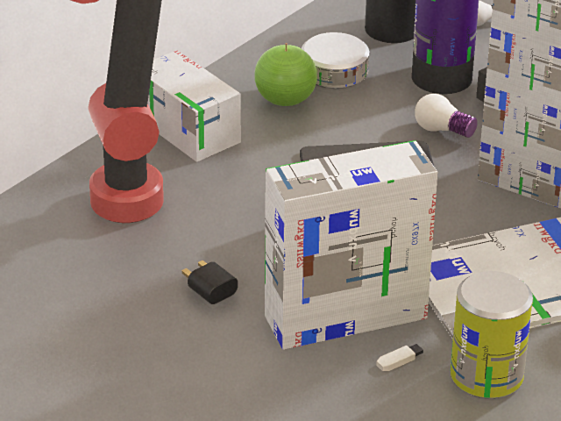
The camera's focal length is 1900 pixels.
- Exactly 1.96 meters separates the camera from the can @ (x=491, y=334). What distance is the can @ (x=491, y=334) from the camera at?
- 1.96 meters
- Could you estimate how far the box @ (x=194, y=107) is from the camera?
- about 2.33 meters
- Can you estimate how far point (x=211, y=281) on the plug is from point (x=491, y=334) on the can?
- about 0.35 meters
